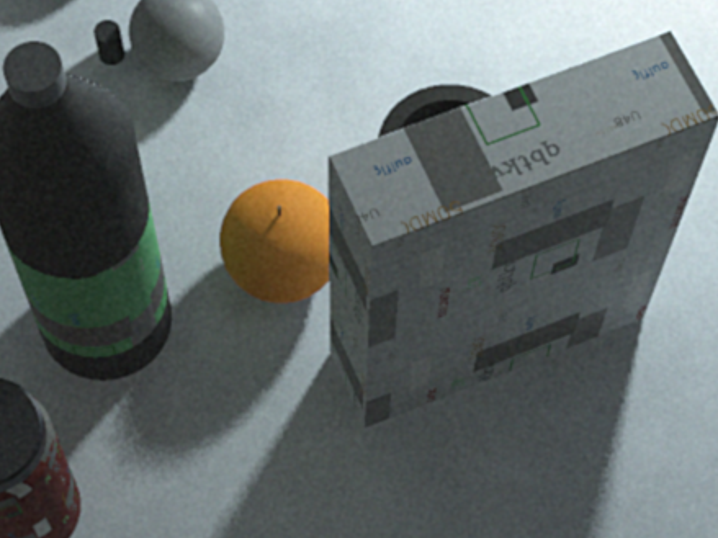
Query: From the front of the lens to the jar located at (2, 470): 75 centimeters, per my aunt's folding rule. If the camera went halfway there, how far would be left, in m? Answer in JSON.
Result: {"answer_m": 0.375}
